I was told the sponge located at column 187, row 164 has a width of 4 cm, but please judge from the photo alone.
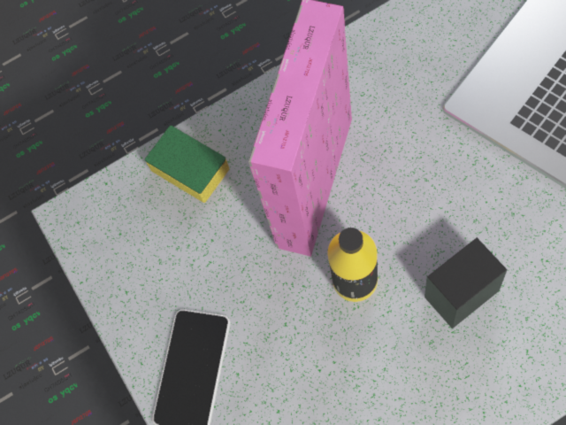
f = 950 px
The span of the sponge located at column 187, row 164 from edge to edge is 7 cm.
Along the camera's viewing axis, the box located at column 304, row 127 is 107 cm out.
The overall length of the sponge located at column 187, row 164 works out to 11 cm.
